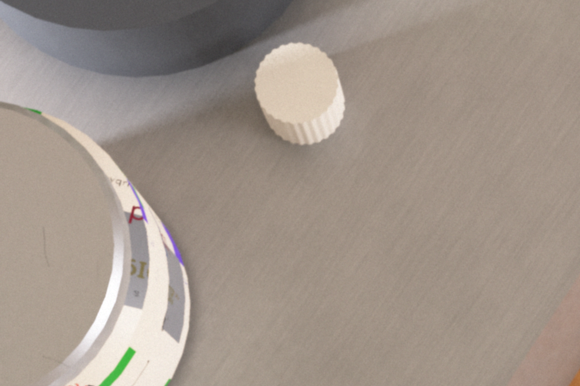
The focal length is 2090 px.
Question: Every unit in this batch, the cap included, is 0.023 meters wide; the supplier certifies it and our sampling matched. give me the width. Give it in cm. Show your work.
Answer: True span = 2.3 cm (as stated)
Answer: 2.3 cm
